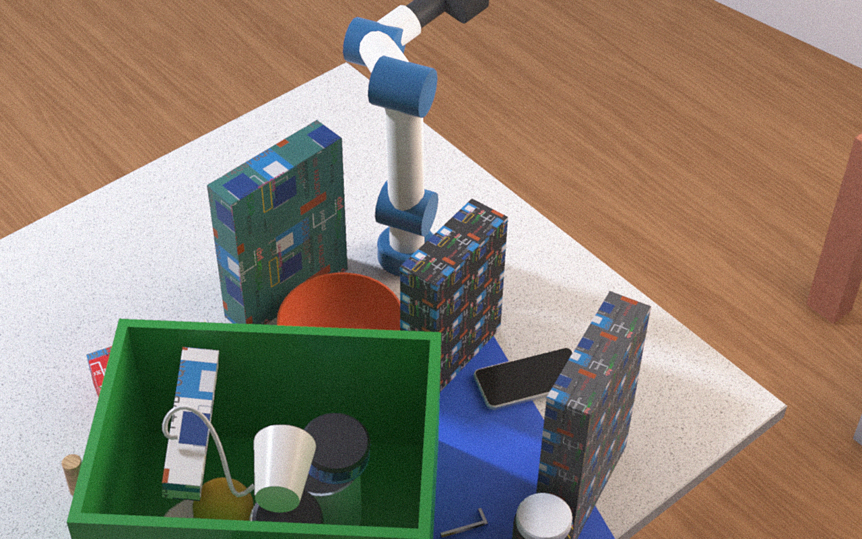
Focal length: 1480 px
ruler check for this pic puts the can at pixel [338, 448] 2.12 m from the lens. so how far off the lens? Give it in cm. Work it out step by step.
Depth = 212.0 cm (from the question)
There's nothing to calculate: the depth is 212.0 cm.
